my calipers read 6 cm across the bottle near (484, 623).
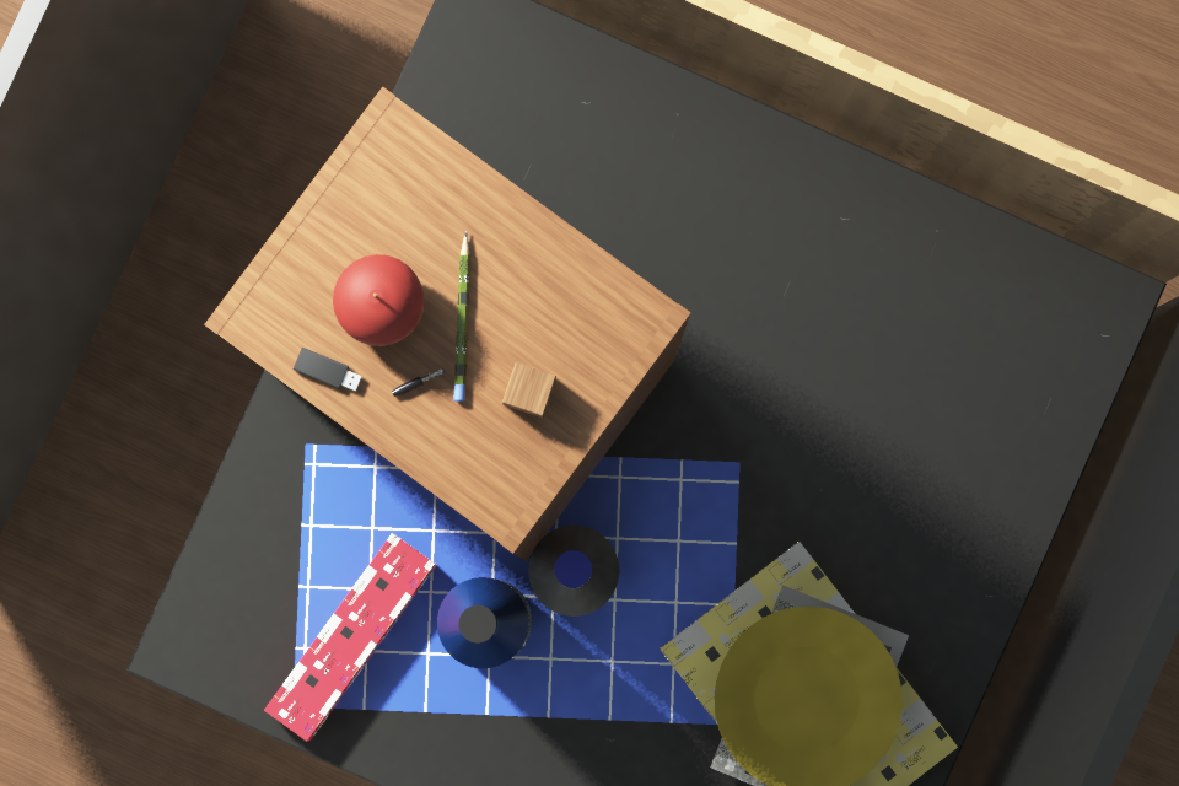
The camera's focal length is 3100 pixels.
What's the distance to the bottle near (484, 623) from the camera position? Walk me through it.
Real size = 6.0 cm (as stated)
Edges: (437, 622), (531, 622)
Apparent size = 531 - 437 = 94 px
Depth = focal length * real size / apparent size = 3100 * 6.0 / 94 = 197.9 cm
